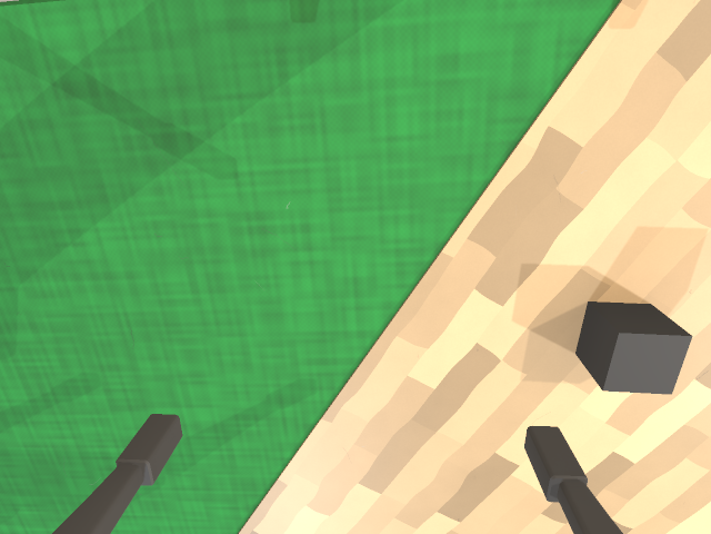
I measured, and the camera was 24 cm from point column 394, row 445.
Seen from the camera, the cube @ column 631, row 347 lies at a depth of 17.5 cm.
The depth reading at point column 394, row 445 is 24 cm.
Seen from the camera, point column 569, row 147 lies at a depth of 17.6 cm.
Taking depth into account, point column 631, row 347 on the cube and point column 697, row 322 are 5.4 cm apart.
